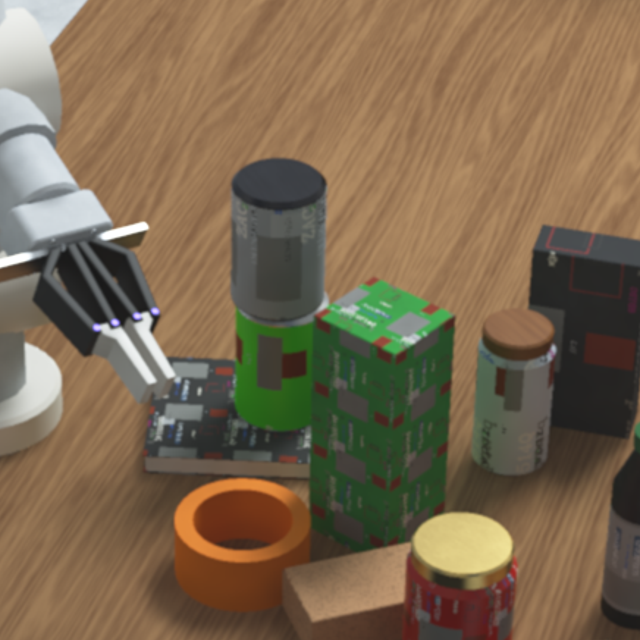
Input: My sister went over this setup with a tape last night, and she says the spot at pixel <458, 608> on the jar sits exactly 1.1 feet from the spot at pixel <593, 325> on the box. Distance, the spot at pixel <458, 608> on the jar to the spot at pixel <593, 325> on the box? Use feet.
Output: 1.1 feet.
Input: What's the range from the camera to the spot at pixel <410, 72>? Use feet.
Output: 8.6 feet.
